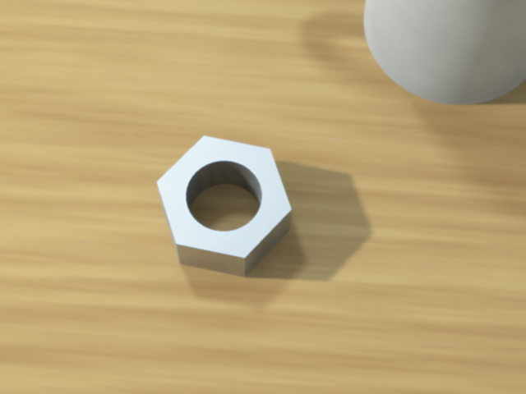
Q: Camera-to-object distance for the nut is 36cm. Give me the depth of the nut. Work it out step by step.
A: Depth ≈ 36.0 cm, as given
There's nothing to calculate: the depth is 36.0 cm.
